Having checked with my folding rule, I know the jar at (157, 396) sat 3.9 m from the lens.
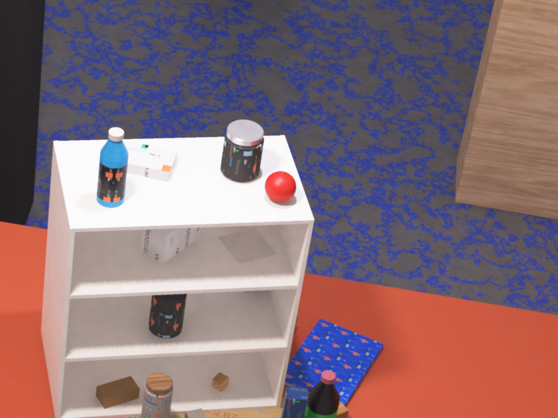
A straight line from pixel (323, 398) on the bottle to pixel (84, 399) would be 0.5 m long.
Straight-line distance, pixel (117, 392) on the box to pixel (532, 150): 2.1 m.
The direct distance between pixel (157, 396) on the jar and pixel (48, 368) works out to 0.3 m.
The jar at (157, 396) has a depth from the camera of 3.9 m.
